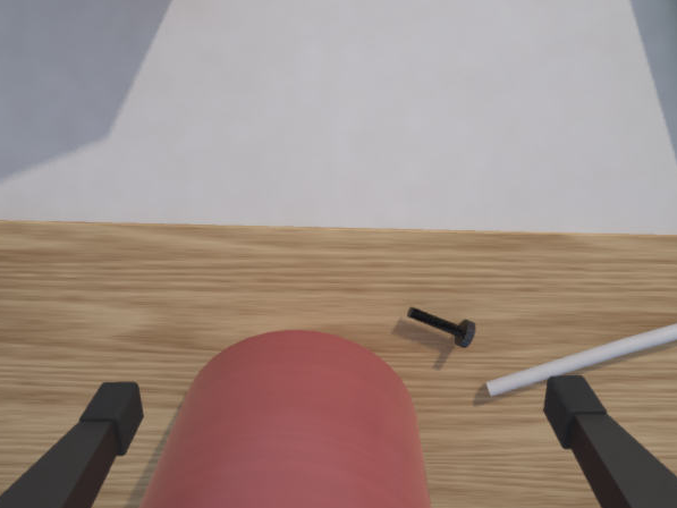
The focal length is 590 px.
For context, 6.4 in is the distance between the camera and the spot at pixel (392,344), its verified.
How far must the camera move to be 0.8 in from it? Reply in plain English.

It works out to 5.6 in.

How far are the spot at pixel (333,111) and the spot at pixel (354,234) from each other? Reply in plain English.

Straight line: 1.2 in.

